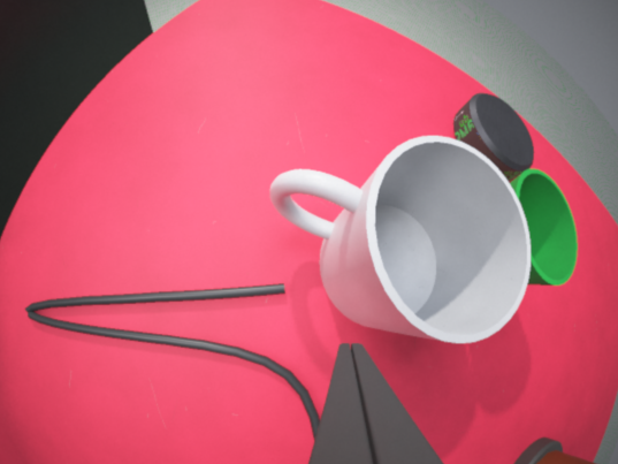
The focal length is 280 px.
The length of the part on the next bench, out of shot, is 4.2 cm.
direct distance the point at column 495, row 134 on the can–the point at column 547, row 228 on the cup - 9.1 cm.
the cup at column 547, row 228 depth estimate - 13.8 cm.
